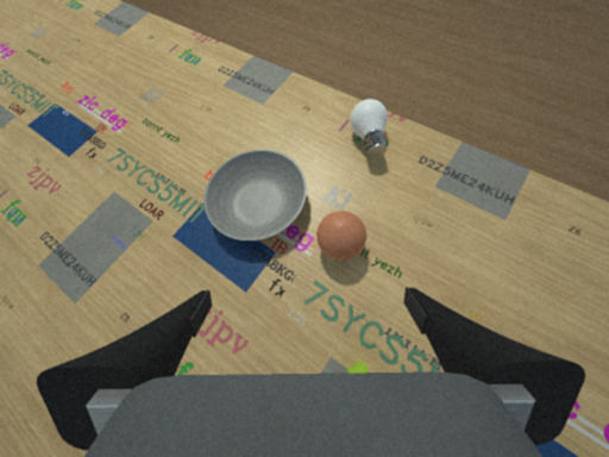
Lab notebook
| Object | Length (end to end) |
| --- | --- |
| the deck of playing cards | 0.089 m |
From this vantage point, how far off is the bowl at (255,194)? 0.372 m.
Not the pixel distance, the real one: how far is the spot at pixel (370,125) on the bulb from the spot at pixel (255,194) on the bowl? 0.177 m.
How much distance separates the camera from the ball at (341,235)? 0.283 m.
